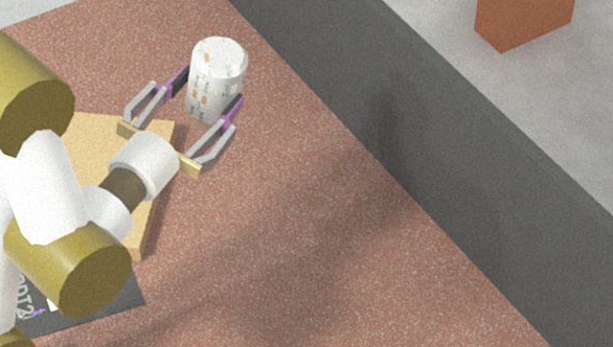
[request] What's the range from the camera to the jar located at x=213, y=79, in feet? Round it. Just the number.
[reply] 5
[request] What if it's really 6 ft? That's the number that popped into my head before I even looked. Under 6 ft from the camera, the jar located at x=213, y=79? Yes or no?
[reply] Yes
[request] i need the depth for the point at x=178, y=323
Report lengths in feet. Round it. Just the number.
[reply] 6
